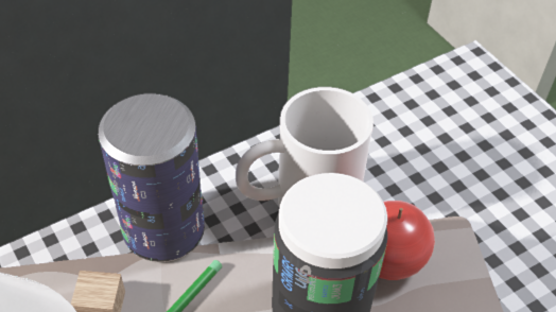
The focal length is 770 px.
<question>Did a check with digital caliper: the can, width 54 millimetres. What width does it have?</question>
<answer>54 millimetres</answer>
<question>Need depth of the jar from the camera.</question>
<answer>Roughly 395 millimetres</answer>
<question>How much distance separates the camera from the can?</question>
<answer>Roughly 440 millimetres</answer>
